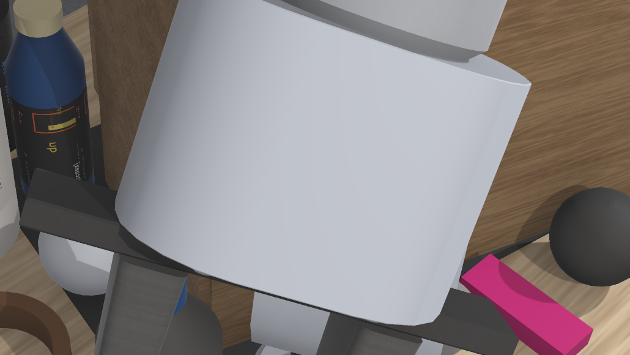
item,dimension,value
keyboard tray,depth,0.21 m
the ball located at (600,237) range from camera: 0.783 m.
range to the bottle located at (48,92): 0.766 m.
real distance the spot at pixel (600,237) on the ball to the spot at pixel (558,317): 0.059 m.
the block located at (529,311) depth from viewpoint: 0.787 m.
